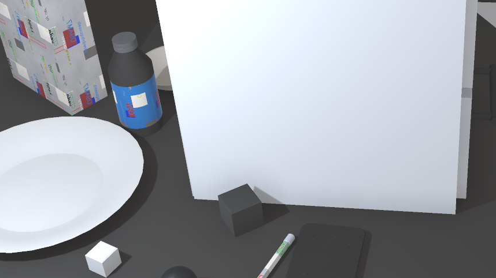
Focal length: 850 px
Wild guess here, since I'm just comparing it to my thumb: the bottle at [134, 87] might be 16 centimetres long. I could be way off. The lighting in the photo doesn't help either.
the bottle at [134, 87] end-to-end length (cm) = 14
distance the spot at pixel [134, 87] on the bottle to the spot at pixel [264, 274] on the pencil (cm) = 32
